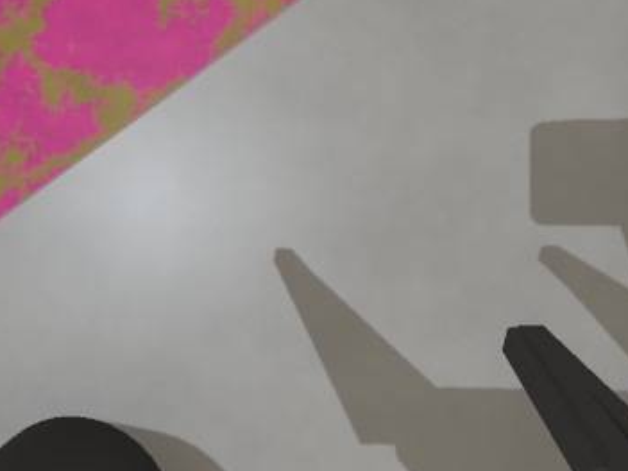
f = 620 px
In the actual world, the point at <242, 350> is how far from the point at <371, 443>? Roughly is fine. 6 centimetres
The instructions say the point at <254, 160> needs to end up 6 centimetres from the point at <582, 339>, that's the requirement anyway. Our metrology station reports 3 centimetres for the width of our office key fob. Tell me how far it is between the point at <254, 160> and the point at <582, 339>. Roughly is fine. 14 centimetres
